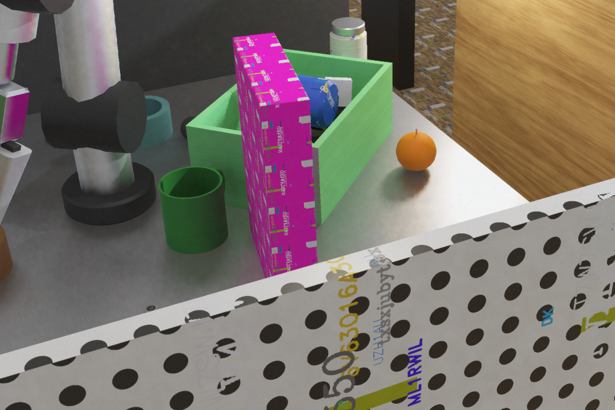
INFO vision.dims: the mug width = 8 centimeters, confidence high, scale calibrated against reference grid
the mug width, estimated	8 centimeters.
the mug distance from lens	108 centimeters.
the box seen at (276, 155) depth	89 centimeters.
